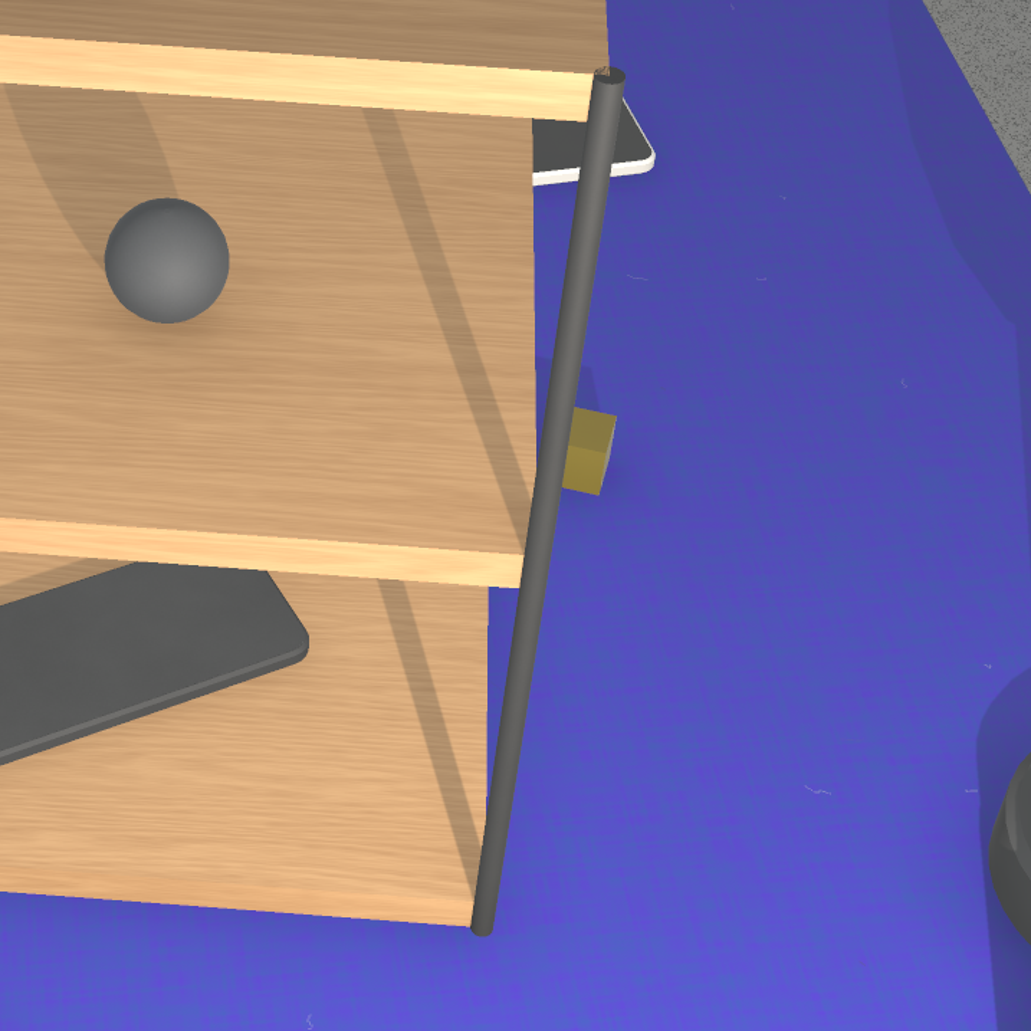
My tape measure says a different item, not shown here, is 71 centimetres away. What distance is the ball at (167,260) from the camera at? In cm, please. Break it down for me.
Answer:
Physical size ≈ 4.2 cm
Endpoints: (105, 260), (229, 260)
Size in the image = 229 − 105 = 124 px
Focal length ≈ 2440 px
Distance = focal length × physical size / size in the image = 2440 × 4.2 / 124 = 82.6 cm
